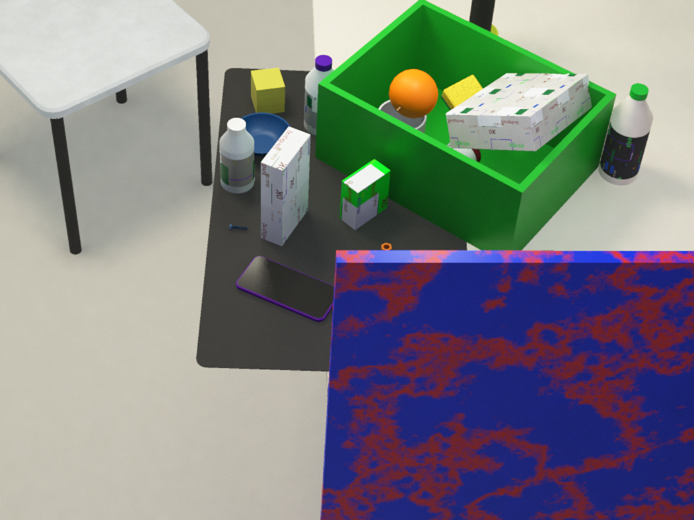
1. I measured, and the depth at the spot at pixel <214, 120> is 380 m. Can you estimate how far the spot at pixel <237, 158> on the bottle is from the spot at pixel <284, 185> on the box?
About 0.15 m, straight-line.
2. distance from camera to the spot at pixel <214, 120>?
I think there's been a mix-up: it looks like 3.68 m, not 380 m.
